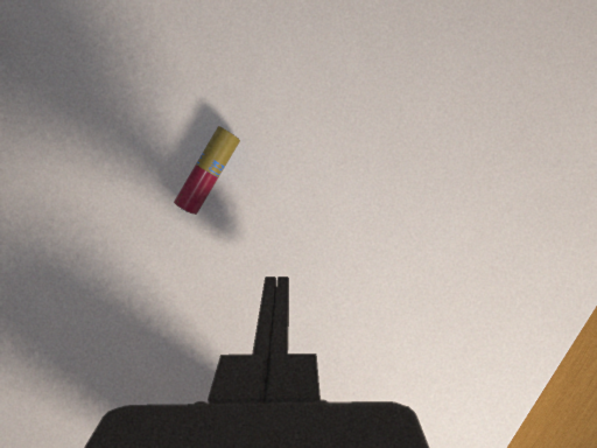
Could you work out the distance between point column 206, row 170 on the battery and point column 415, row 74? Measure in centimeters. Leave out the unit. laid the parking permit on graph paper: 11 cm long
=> 14.3
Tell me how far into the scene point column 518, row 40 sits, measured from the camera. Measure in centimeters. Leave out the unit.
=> 19.2
